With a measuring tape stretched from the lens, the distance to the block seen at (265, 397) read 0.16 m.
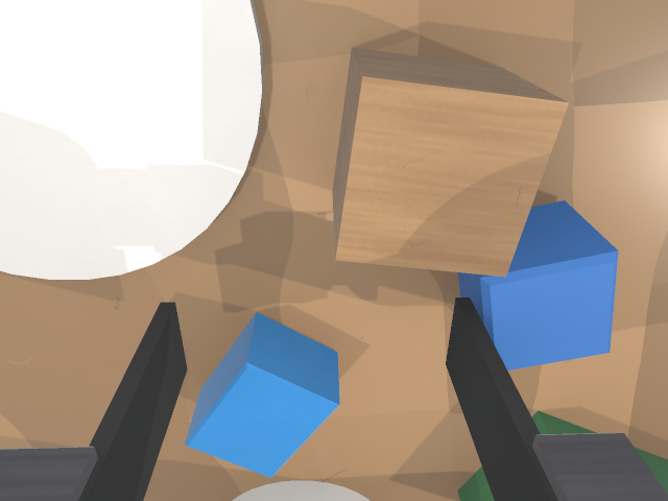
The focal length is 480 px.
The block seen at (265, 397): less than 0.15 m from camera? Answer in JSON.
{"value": false}

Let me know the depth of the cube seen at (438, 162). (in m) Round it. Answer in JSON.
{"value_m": 0.1}

